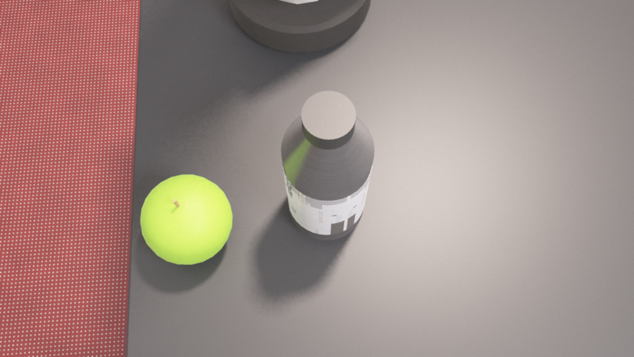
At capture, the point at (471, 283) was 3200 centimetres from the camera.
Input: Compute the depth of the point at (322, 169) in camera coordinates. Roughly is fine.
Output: 35 centimetres
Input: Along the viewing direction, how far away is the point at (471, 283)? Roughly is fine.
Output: 3200 centimetres can't be right. It looks like about 44 centimetres.
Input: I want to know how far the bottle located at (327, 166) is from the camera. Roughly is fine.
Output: 35 centimetres
